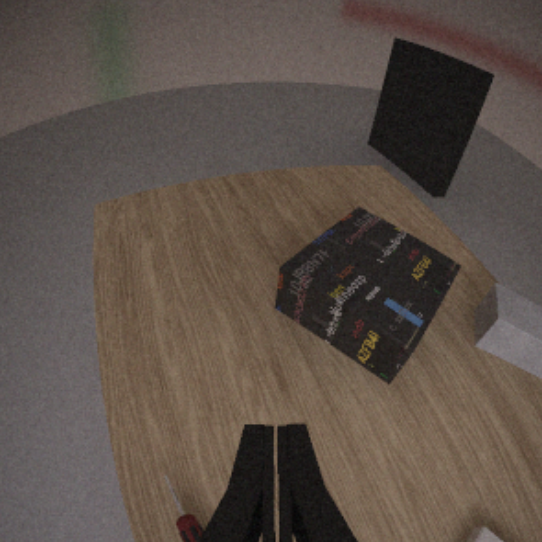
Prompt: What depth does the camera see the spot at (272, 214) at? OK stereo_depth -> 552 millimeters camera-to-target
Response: 552 millimeters

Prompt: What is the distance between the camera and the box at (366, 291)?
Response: 342 millimeters

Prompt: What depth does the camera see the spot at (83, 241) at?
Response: 1800 millimeters

